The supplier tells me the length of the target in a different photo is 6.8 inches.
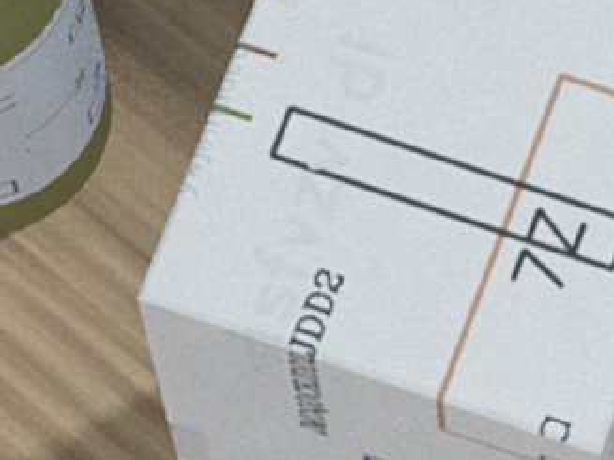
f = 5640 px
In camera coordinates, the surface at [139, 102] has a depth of 39.8 inches.
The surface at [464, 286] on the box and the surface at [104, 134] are 9 inches apart.
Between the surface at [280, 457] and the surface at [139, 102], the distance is 7.2 inches.
